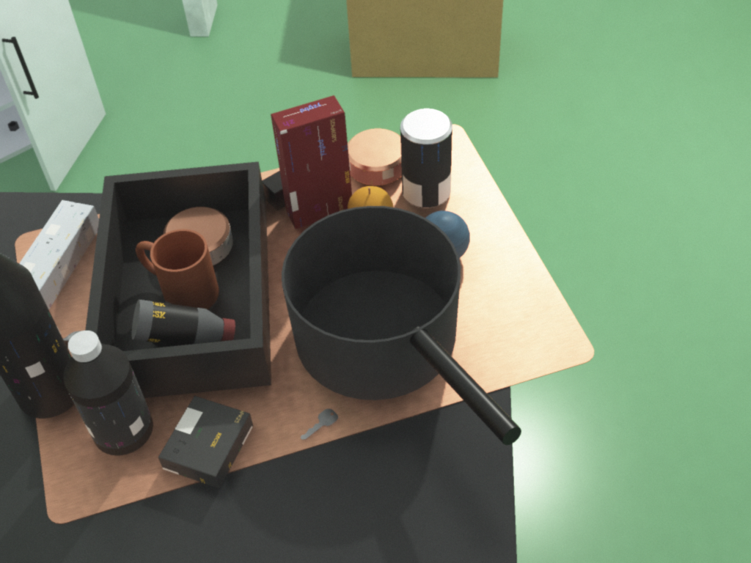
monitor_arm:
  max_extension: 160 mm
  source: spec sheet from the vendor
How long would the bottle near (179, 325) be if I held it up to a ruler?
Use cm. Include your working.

Depth ≈ 109.8 cm
Endpoints: (133, 319), (234, 332)
Apparent size = √((234 − 133)² + (332 − 319)²) = 102 px
Focal length ≈ 970 px
Physical size = depth × apparent size ÷ focal length = 109.8 × 102 ÷ 970 = 11.5 cm
